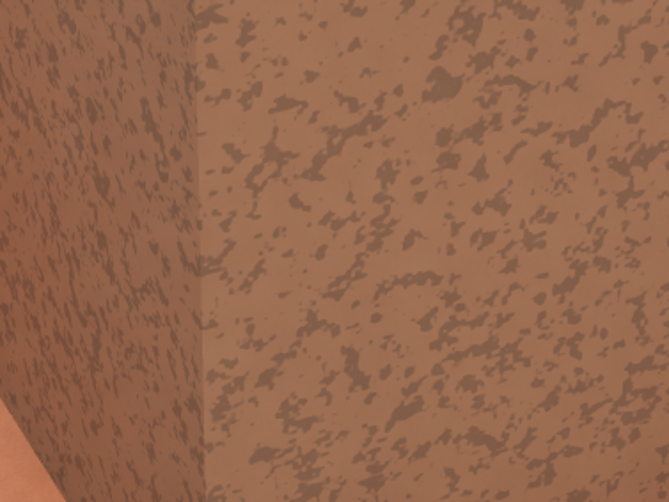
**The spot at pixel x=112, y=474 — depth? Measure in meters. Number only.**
0.66

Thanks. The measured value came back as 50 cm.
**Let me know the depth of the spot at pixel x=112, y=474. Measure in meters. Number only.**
0.5

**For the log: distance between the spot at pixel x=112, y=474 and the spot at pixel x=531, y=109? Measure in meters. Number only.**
0.095

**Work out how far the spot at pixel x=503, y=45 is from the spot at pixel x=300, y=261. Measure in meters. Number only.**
0.039

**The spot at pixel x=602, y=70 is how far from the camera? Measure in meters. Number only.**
0.449

